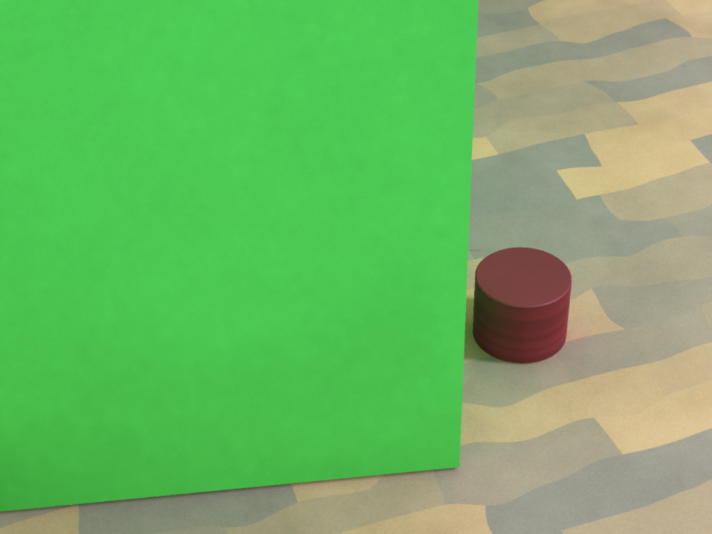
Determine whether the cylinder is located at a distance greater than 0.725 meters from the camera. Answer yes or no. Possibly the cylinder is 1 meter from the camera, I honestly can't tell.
No

